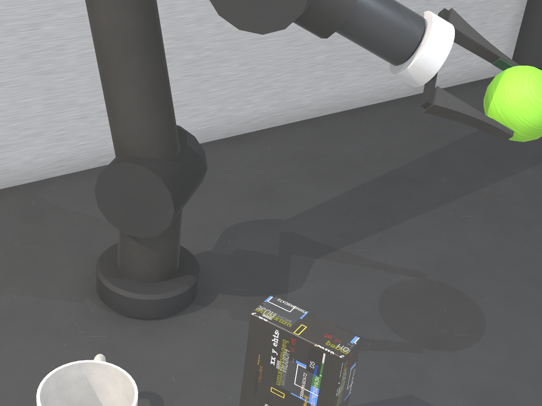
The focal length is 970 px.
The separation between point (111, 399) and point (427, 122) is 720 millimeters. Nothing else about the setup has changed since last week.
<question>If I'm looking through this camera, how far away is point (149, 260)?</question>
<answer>Around 925 millimeters</answer>
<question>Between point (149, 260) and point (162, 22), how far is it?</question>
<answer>Around 328 millimeters</answer>
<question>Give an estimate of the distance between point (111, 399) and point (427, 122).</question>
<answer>720 millimeters</answer>
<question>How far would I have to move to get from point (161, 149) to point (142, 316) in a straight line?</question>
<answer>Around 173 millimeters</answer>
